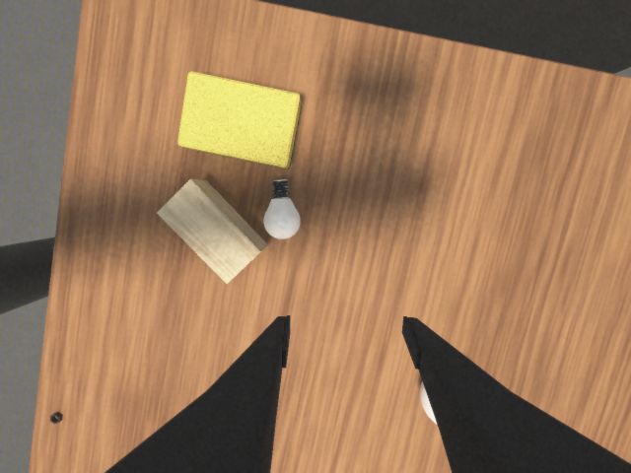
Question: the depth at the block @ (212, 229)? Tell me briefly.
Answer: The block @ (212, 229) sits 309 millimetres from the camera.

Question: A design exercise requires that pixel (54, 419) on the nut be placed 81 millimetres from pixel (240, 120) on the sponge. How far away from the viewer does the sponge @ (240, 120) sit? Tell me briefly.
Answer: The sponge @ (240, 120) sits 308 millimetres from the camera.

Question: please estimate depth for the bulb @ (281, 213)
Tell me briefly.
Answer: The depth of the bulb @ (281, 213) is 318 millimetres.

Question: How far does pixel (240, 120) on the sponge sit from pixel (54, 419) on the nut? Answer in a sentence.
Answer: The straight-line distance between pixel (54, 419) on the nut and pixel (240, 120) on the sponge is 361 millimetres.

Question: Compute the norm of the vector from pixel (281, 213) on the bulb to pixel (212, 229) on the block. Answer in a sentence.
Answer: As the crow flies, pixel (281, 213) on the bulb to pixel (212, 229) on the block is 60 millimetres.

